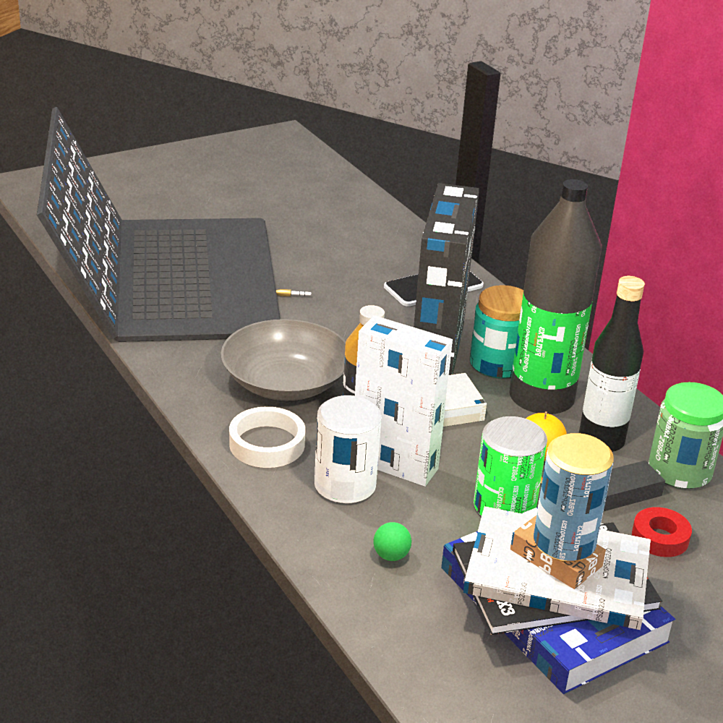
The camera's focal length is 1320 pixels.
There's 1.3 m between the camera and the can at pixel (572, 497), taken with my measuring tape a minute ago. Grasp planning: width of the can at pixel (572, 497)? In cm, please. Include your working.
Depth ~ 130.0 cm, as given
Endpoints: (541, 492), (604, 502)
Size in pixels = sqrt((604 - 541)**2 + (502 - 492)**2) = 64 px
Real size = depth * size in pixels / focal length = 130.0 * 64 / 1320 = 6.3 cm
